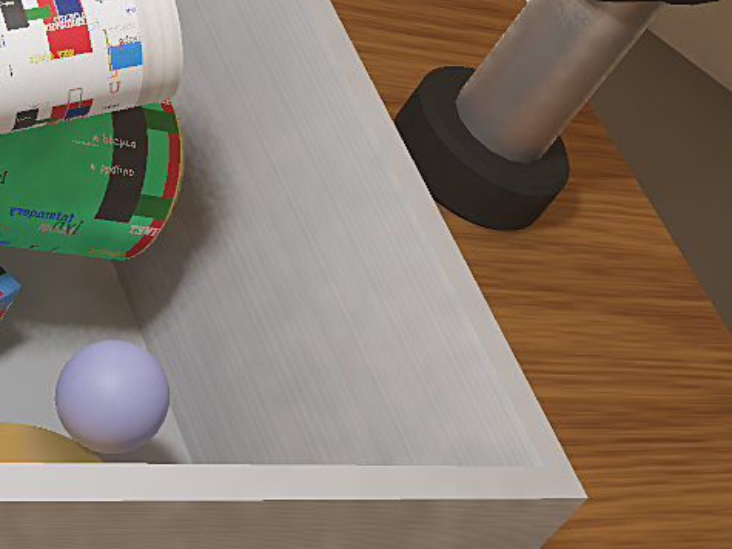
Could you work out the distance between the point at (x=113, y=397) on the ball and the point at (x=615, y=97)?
Approximately 2.419 metres
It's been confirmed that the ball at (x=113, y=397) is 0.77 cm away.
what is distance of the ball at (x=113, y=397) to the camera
I think there's been a mix-up: it looks like 0.767 metres, not 0.77 cm.
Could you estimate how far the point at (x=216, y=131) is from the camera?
Approximately 0.862 metres
